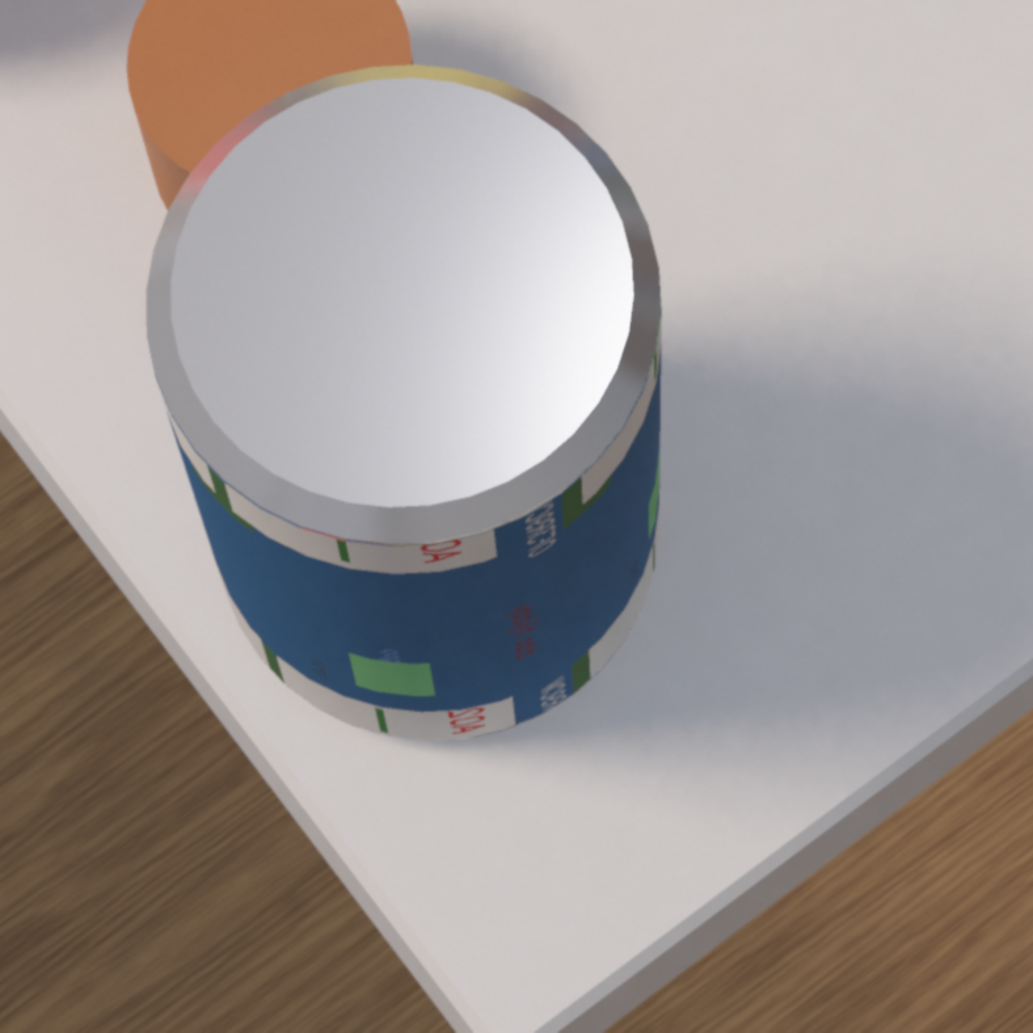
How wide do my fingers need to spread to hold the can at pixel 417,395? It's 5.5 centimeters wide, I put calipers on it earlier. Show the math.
Actual span = 5.5 cm (given)
So the width is 5.5 cm.
